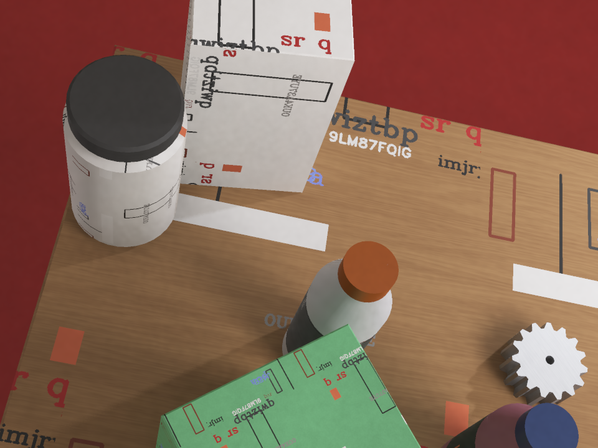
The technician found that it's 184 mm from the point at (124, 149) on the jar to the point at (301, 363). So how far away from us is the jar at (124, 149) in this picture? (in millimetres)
~544 mm.
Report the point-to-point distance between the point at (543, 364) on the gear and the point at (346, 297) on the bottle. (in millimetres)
~215 mm.
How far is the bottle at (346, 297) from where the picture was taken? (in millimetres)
~532 mm.
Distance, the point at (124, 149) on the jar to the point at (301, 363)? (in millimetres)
184 mm.
